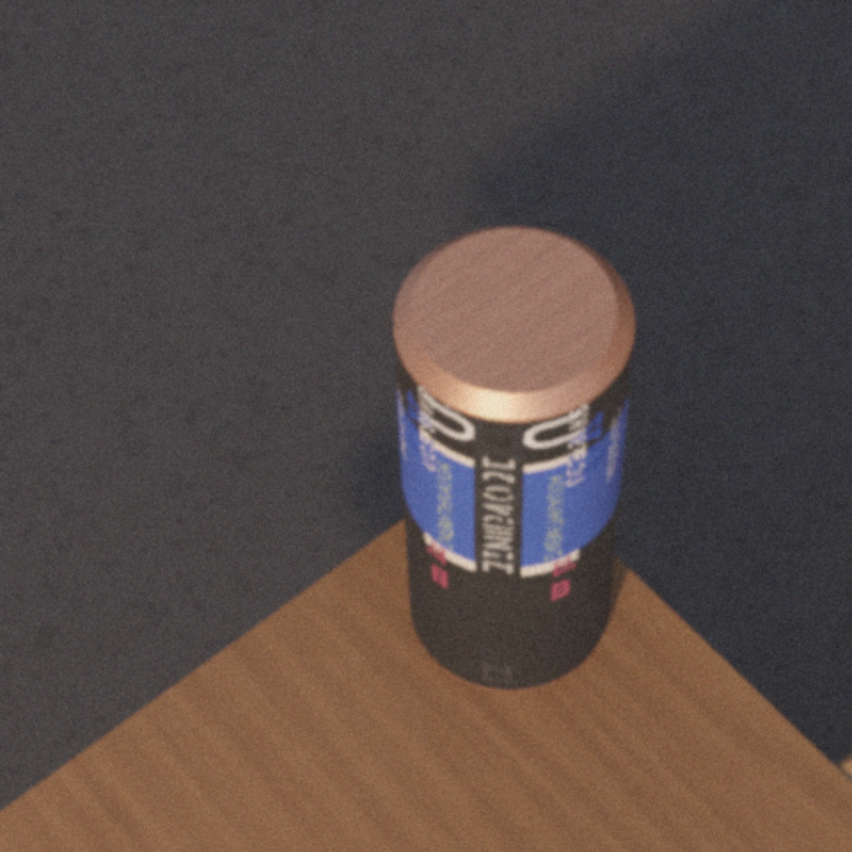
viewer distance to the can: 489mm
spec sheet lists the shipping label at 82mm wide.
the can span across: 51mm
